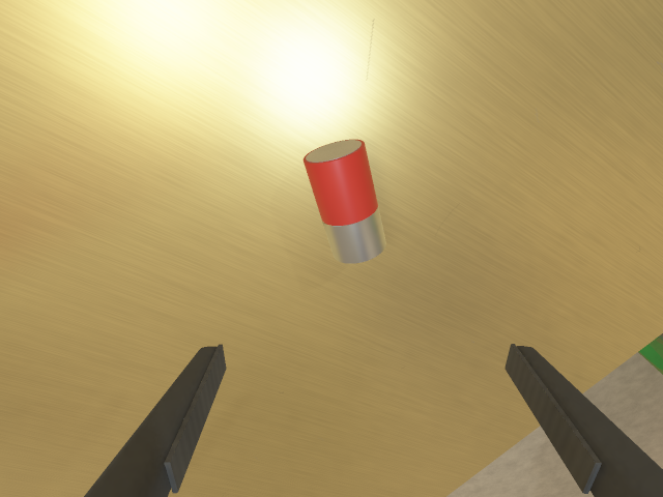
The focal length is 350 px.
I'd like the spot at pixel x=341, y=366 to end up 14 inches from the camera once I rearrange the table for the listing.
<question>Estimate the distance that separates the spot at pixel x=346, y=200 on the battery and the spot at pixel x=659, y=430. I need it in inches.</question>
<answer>Approx. 101.8 inches</answer>
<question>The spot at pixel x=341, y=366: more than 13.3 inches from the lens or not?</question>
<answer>No</answer>
